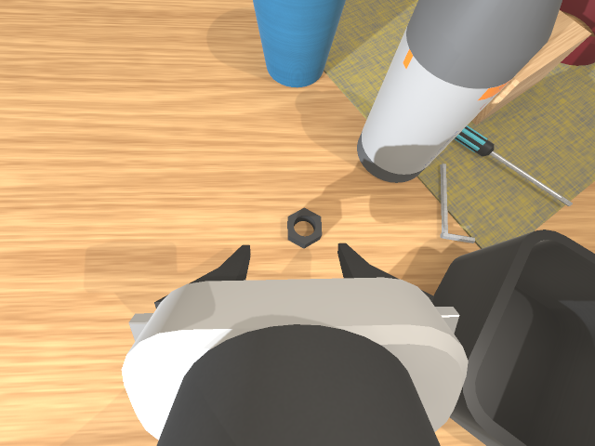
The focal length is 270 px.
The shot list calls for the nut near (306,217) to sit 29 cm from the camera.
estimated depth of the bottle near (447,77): 14 cm
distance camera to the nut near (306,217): 21 cm
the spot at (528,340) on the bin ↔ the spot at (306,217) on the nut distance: 18 cm
